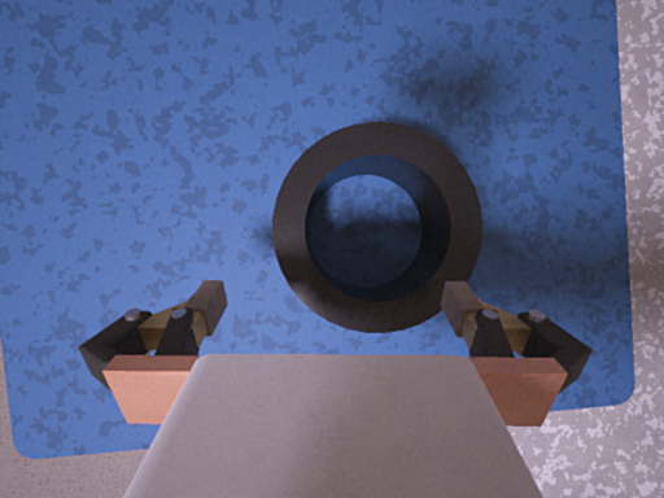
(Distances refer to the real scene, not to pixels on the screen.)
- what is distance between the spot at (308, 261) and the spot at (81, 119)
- about 18.3 cm
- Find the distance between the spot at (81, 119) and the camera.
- about 19.5 cm
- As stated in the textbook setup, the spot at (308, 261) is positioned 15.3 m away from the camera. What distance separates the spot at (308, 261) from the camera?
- Roughly 15.3 cm. The 15.3 m figure must have the wrong number or unit.
